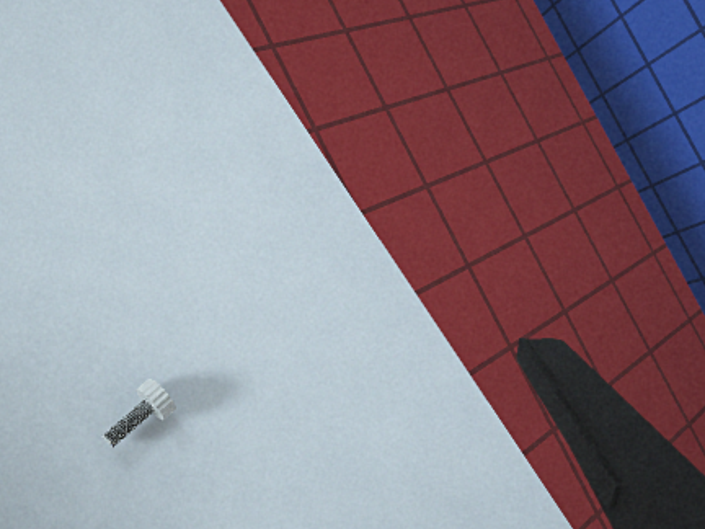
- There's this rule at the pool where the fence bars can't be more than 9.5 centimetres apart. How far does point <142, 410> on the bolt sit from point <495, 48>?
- approximately 28.1 centimetres
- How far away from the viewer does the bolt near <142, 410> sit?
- approximately 20 centimetres
